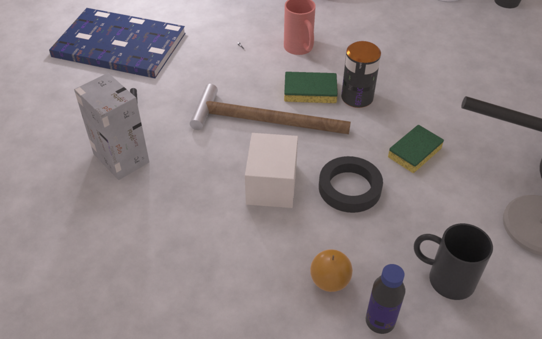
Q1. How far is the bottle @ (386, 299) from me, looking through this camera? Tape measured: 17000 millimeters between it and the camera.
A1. That 17000 millimeters doesn't fit this picture. I'd estimate 852 millimeters.

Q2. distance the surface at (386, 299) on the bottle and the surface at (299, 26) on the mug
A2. 677 millimeters

